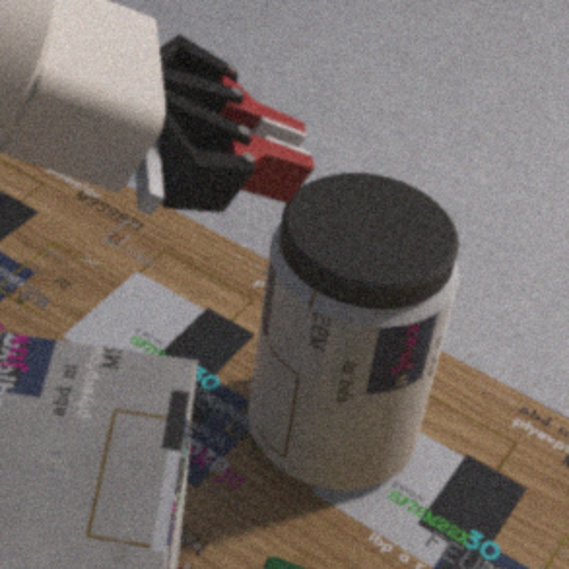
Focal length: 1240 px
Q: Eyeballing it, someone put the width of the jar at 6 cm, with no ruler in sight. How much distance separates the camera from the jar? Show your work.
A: Physical size ≈ 7.9 cm
Endpoints: (261, 318), (442, 344)
Size in pixels = √((442 - 261)² + (344 - 318)²) = 183 px
Distance = focal length · physical size / size in pixels = 1240 · 7.9 / 183 = 53.5 cm
